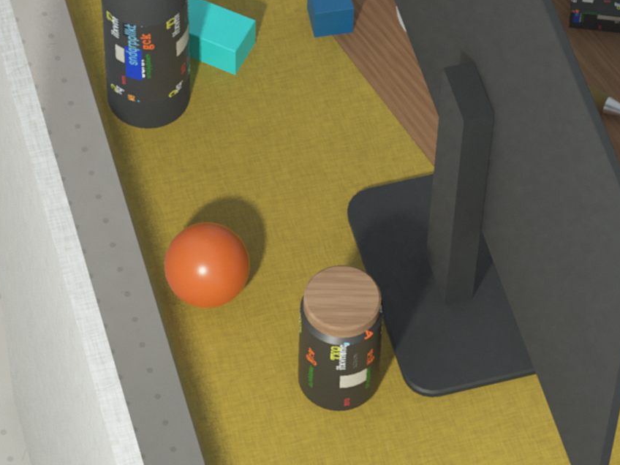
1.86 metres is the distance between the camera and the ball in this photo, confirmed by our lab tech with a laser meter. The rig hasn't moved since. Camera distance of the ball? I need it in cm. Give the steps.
Depth: about 186.0 cm (your figure)
No estimate is needed, so the answer is 186.0 cm.
